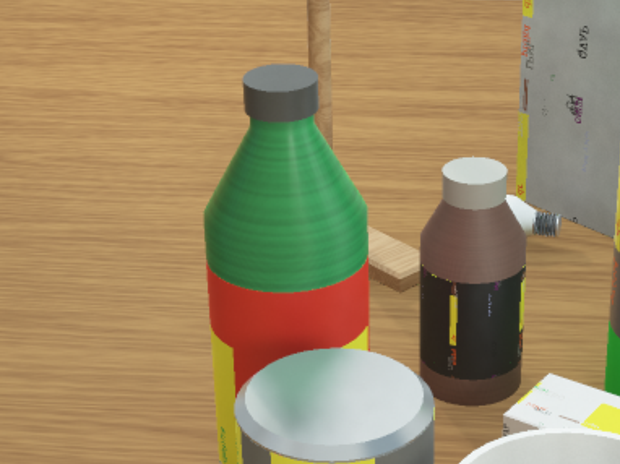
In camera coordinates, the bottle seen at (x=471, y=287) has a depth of 76 cm.
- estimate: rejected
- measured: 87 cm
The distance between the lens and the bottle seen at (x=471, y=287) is 87 cm.
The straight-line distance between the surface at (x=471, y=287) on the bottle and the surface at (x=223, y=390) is 15 cm.
